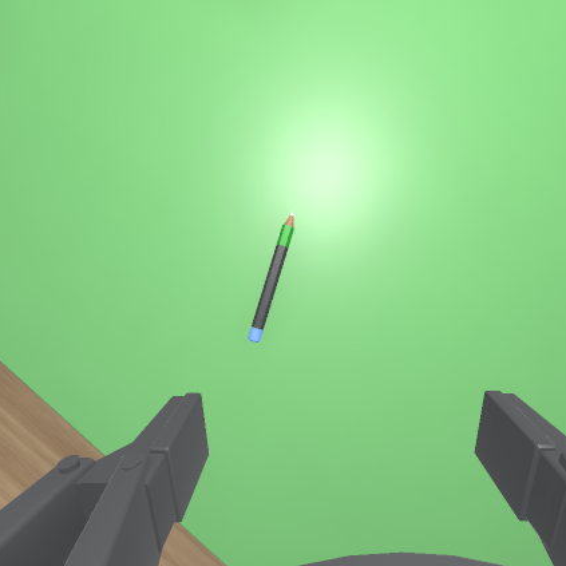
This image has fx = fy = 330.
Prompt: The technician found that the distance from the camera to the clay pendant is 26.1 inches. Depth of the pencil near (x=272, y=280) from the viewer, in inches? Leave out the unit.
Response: 8.9

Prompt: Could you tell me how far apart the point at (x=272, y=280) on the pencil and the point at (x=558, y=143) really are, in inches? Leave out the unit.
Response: 9.4

